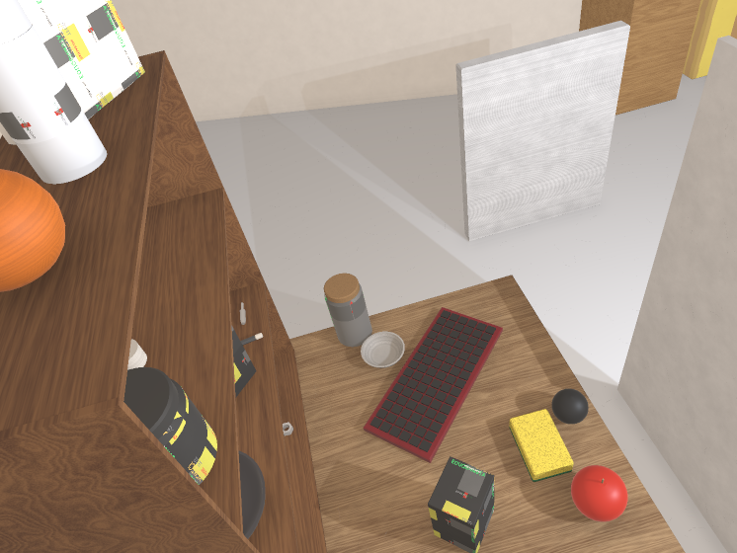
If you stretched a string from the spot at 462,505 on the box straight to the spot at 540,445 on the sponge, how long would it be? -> 7.7 inches
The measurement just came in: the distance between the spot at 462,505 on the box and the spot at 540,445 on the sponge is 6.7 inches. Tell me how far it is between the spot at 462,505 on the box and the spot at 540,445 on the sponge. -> 6.7 inches
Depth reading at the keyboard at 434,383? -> 32.8 inches
